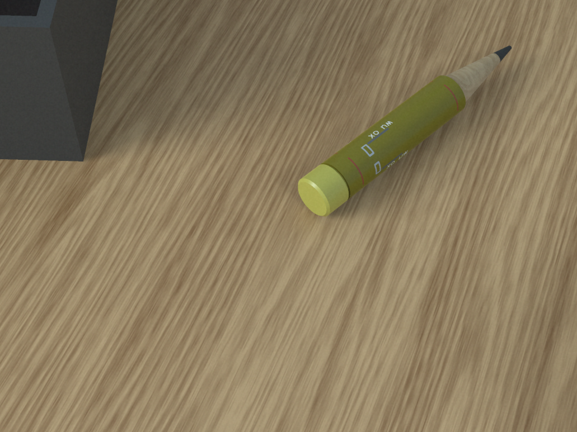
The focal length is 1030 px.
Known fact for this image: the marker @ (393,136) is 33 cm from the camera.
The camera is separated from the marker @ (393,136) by 33 cm.
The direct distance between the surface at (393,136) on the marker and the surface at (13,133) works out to 12 cm.
